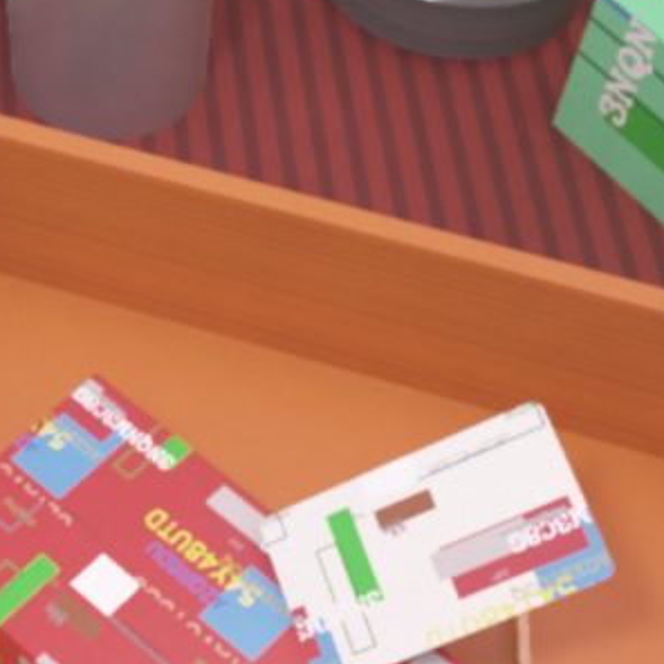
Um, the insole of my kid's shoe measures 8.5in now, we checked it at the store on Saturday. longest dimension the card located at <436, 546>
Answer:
I make the card located at <436, 546> about 3.4in.
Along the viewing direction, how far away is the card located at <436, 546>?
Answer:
About 16.9in from the camera.
